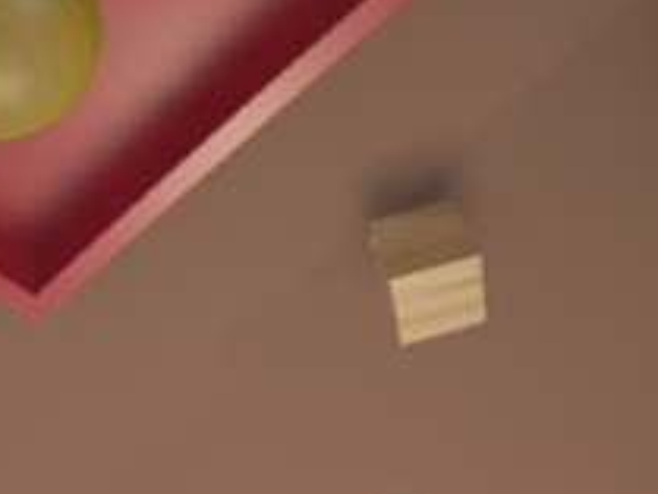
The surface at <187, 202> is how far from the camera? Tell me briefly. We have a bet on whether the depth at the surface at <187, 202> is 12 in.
11.4 in.
